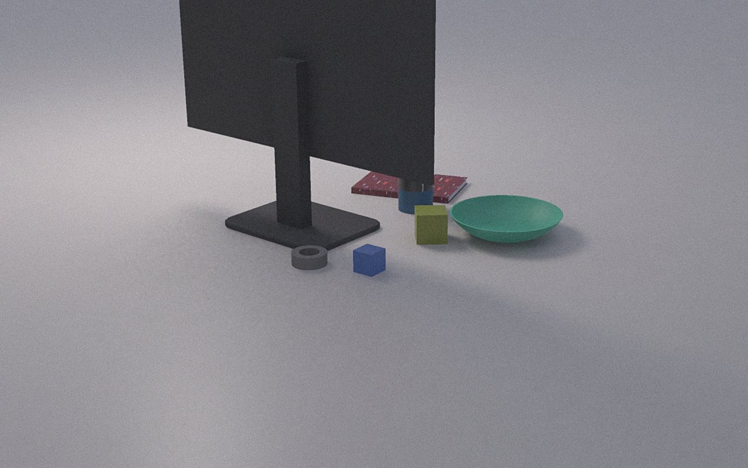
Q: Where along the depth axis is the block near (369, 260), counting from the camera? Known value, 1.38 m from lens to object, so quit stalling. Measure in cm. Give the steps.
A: Depth ≈ 138.0 cm (given)
No estimate is needed, so the answer is 138.0 cm.
